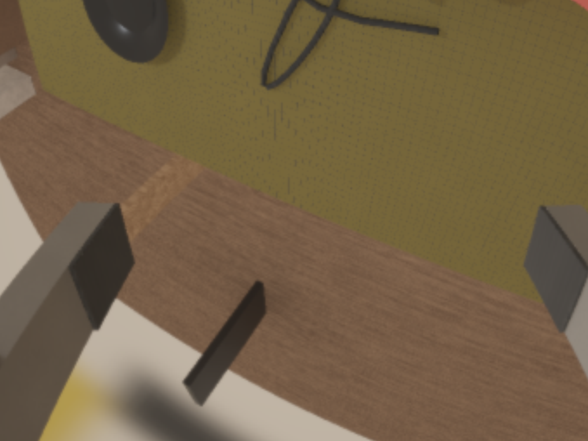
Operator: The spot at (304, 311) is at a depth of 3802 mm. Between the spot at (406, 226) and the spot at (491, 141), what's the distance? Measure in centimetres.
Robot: About 19.8 centimeters.
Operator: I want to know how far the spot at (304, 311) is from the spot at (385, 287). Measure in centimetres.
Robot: About 103.8 centimeters.
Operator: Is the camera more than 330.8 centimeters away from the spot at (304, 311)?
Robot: Yes.
